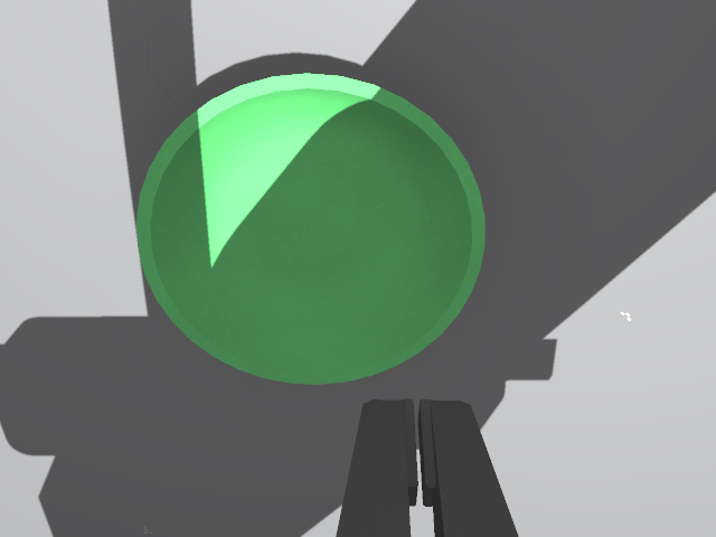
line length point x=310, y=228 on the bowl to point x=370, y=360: 3.6 centimetres.
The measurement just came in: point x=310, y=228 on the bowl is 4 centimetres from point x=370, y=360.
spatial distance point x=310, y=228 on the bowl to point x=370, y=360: 4 centimetres.
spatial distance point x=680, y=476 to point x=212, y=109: 20.6 centimetres.
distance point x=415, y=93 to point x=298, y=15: 3.5 centimetres.
